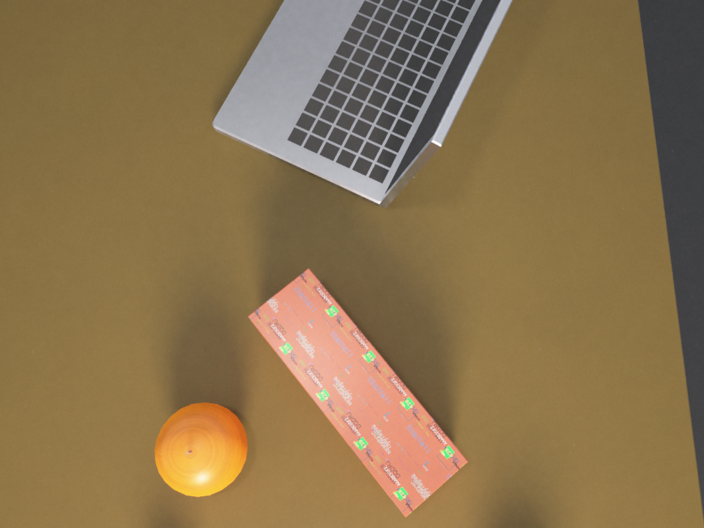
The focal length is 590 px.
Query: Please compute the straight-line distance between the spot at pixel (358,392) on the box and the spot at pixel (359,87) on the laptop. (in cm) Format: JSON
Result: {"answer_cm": 32.7}
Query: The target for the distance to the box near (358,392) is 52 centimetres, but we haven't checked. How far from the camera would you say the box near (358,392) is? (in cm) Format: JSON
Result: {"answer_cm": 50.5}
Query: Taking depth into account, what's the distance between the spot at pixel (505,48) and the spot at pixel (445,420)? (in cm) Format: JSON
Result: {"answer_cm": 41}
